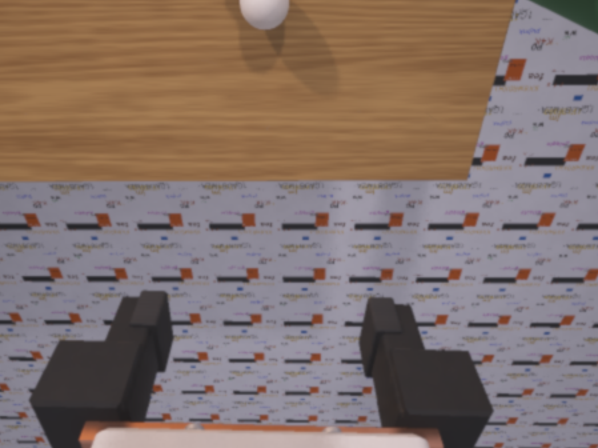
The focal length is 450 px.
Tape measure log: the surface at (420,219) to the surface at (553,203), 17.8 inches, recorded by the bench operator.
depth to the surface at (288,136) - 18.8 inches.
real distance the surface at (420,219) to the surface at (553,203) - 17.8 inches.
